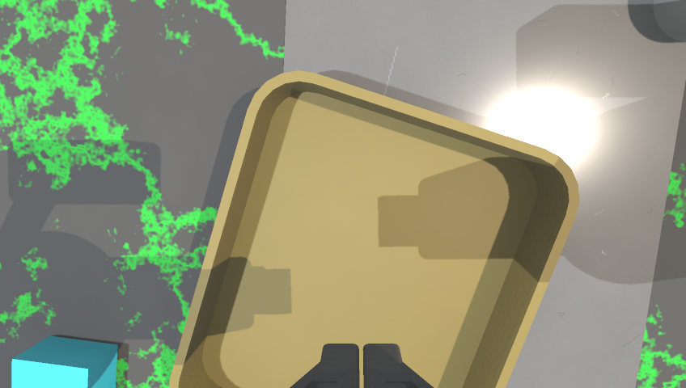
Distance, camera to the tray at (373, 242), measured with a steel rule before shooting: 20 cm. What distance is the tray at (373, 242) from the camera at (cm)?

Based on your figure, 20 cm.

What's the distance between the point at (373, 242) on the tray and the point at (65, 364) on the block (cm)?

I get 17.2 cm.

